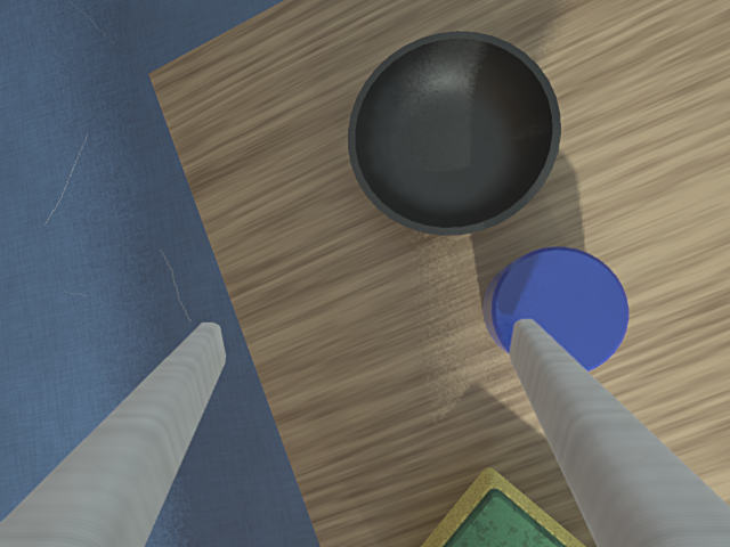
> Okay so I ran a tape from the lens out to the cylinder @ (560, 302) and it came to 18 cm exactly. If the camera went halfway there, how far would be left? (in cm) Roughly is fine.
9 cm
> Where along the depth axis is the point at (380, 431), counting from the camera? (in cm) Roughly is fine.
24 cm
